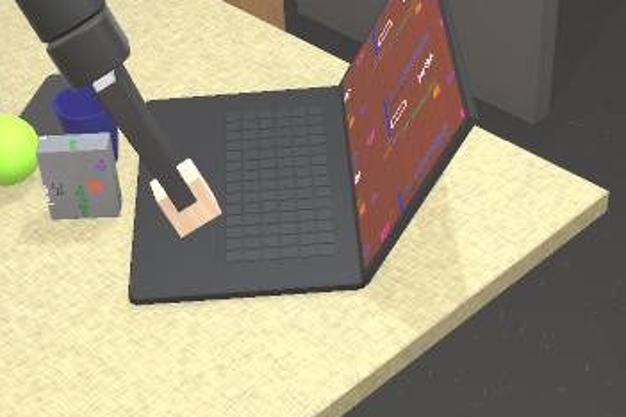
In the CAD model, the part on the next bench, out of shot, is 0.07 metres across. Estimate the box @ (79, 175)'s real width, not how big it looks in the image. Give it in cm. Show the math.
Depth ≈ 136.9 cm
Edges: (41, 178), (116, 174)
Size in the image = sqrt((116 - 41)^2 + (178 - 174)^2) = 75 px
Focal length ≈ 1300 px
True size = depth * size in the image / focal length = 136.9 * 75 / 1300 = 7.9 cm
